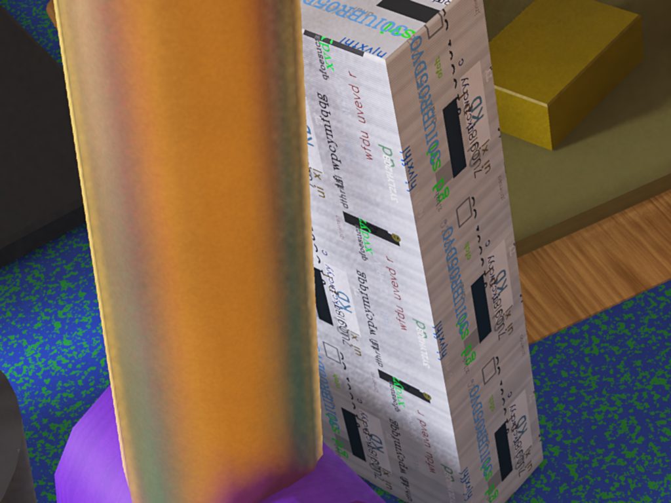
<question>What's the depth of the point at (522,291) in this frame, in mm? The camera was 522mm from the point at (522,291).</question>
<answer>522mm</answer>
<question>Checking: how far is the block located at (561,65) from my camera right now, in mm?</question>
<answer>556mm</answer>
